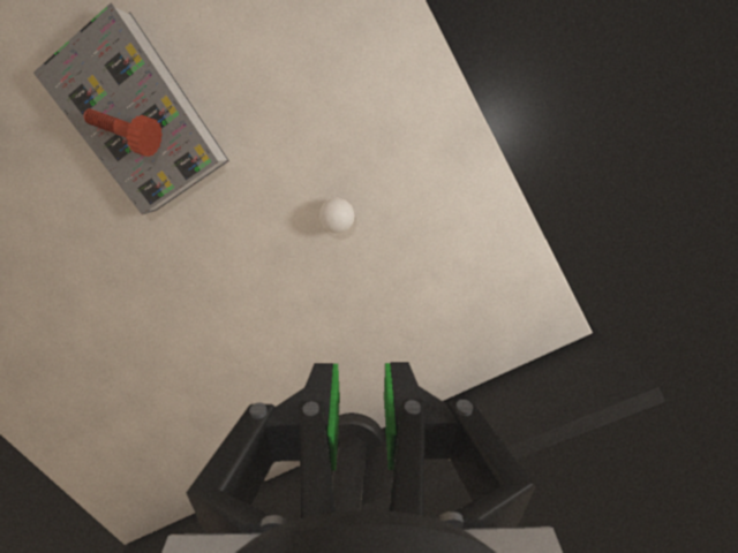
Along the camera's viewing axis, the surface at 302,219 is 0.442 m out.
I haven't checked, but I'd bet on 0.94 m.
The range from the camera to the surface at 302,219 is 0.442 m.
